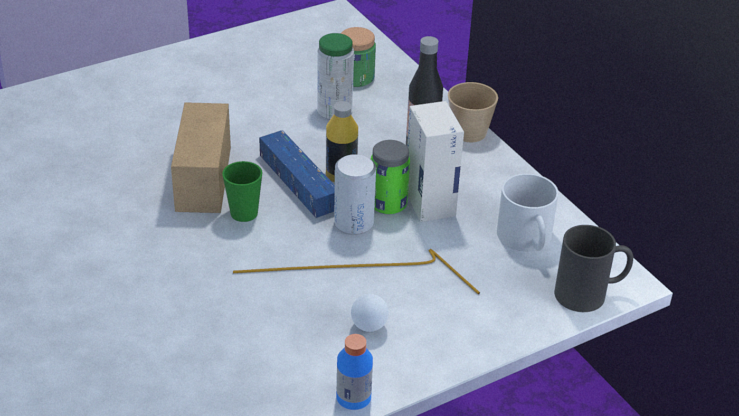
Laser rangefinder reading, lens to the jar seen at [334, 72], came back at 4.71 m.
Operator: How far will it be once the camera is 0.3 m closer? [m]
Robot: Going by the figure you gave, it's 4.41 m.
